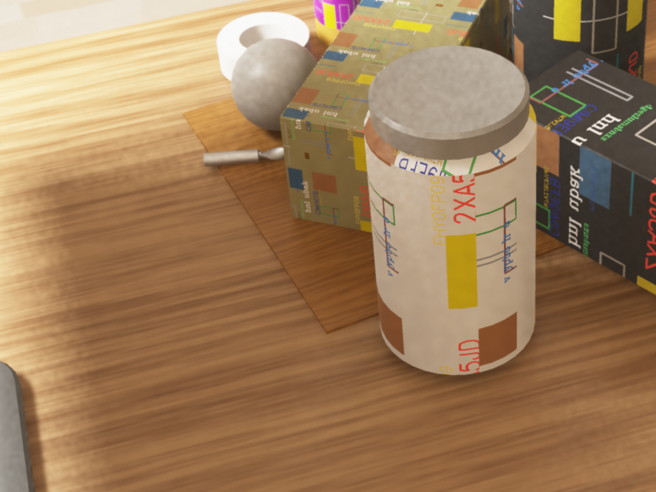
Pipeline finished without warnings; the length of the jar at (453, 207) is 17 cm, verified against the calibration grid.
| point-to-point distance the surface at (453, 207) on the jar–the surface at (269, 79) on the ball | 25 cm |
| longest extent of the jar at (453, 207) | 17 cm |
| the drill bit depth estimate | 94 cm |
